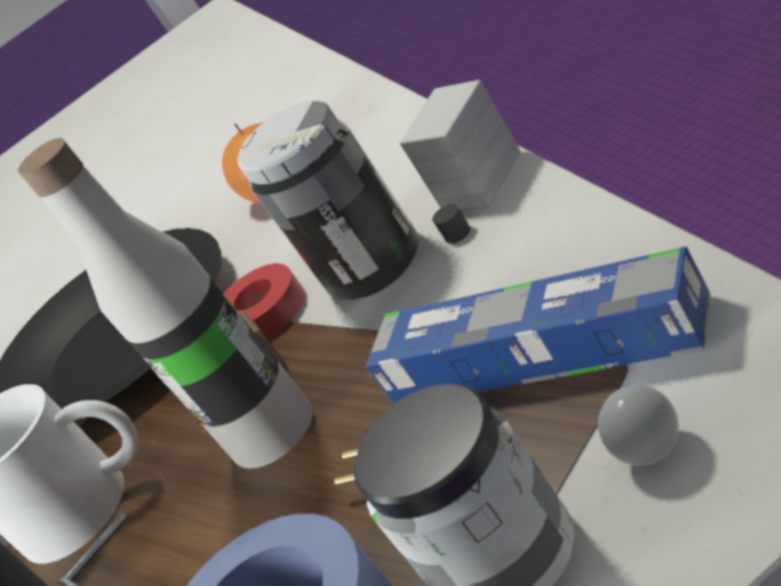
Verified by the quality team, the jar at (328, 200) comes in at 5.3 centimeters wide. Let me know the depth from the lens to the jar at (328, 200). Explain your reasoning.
True size = 5.3 cm, as given
Edges: (284, 232), (375, 170)
Apparent size = sqrt((375 - 284)**2 + (232 - 170)**2) = 110 px
Focal length ~ 1280 px
Distance from the camera = focal length * true size / apparent size = 1280 * 5.3 / 110 = 61.7 cm
